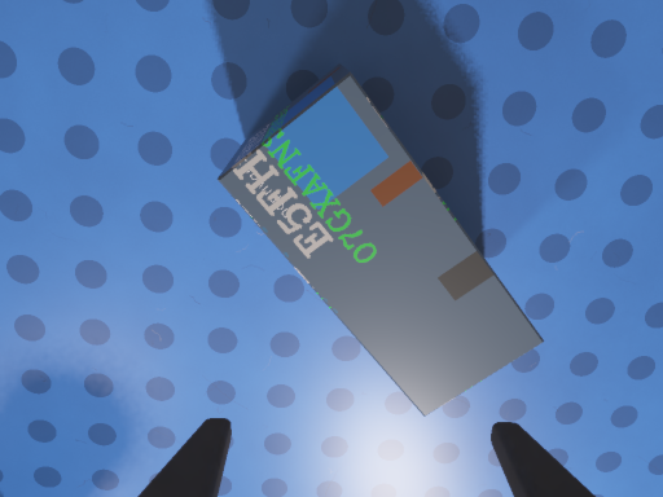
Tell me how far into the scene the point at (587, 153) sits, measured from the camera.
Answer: It's about 253 millimetres away.
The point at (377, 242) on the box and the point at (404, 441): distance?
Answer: Roughly 172 millimetres in a straight line.
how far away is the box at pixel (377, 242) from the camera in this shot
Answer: It's about 184 millimetres away.
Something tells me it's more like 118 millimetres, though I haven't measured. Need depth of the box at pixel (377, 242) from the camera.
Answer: I'd say 184 millimetres.
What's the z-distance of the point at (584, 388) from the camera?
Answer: The depth is 300 millimetres.
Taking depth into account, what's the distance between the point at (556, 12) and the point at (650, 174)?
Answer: About 91 millimetres.
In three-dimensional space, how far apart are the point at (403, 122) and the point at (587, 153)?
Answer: It comes to 89 millimetres.
